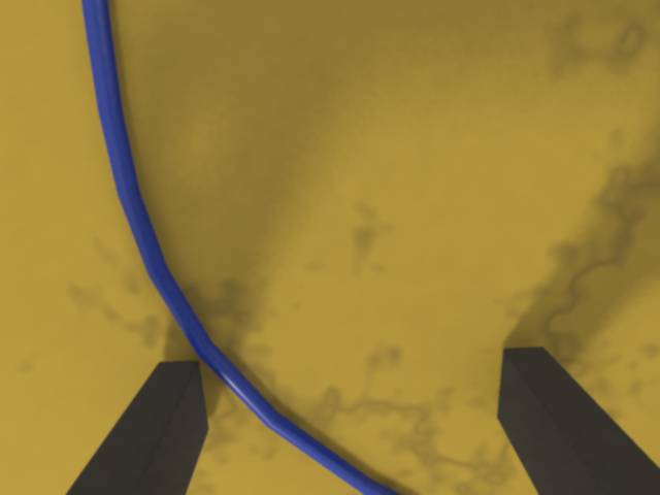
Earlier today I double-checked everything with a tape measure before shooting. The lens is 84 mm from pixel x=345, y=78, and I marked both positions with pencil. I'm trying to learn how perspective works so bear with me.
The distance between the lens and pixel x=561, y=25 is 81 mm.
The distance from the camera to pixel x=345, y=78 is 84 mm.
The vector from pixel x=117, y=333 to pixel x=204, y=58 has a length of 63 mm.
